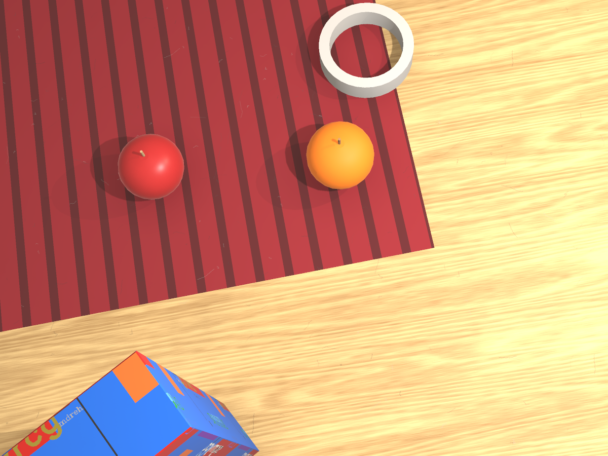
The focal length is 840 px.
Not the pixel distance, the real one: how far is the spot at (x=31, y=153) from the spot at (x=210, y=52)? 21.5 cm
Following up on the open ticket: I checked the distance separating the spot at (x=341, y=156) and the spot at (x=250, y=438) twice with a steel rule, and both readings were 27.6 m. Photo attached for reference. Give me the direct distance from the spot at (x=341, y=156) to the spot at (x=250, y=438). It looks closer to 27.6 cm, so I'd double-check that 27.6 m.
